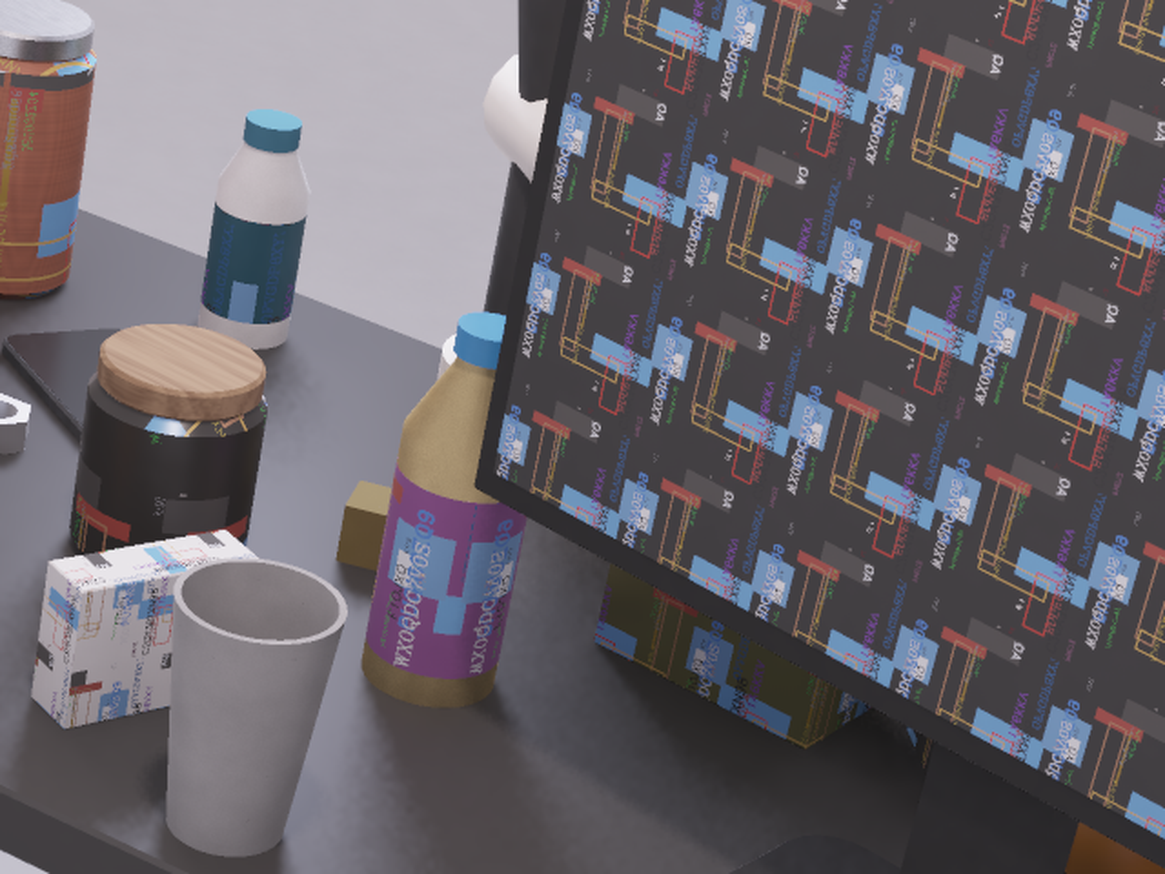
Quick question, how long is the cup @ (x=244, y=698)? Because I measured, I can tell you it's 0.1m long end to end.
0.1m.
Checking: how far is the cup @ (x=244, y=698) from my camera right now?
That's 1.02m.
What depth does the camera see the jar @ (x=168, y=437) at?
1.19m from the camera.
